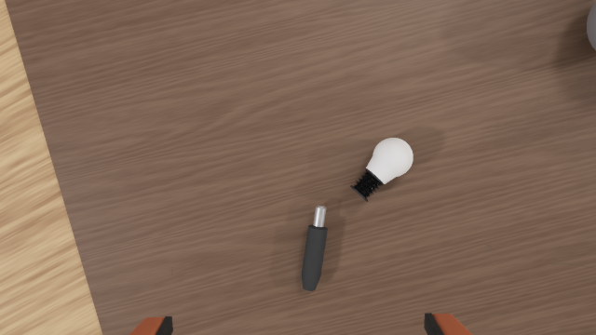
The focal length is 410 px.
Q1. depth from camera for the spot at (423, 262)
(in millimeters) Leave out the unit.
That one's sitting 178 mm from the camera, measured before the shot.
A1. 178

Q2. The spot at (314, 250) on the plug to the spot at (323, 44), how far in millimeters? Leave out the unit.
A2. 86

